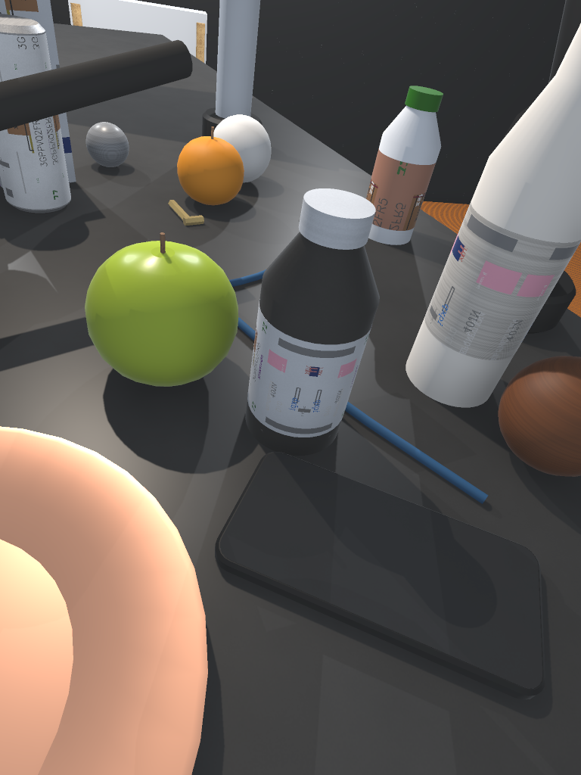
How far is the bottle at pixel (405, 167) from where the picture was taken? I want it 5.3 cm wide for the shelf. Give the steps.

True size ≈ 5.3 cm
Endpoints: (377, 156), (431, 174)
Size in the image = √((431 − 377)² + (174 − 156)²) = 57 px
Focal length ≈ 480 px
Distance = focal length × true size ÷ size in the image = 480 × 5.3 ÷ 57 = 44.6 cm
